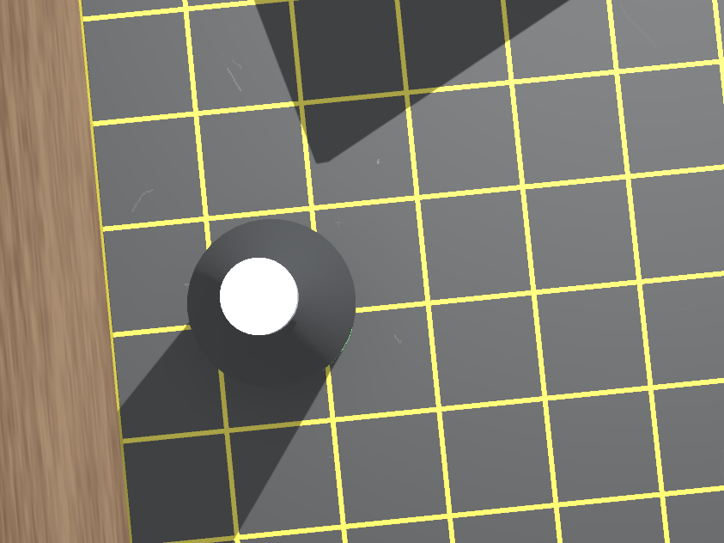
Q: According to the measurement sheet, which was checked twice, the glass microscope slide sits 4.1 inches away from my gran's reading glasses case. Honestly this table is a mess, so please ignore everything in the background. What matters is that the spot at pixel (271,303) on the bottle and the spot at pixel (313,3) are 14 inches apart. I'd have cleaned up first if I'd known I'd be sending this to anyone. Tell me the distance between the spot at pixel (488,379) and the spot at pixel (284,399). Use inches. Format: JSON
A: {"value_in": 4.5}
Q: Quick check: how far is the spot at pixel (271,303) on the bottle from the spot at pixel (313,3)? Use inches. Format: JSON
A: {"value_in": 14}
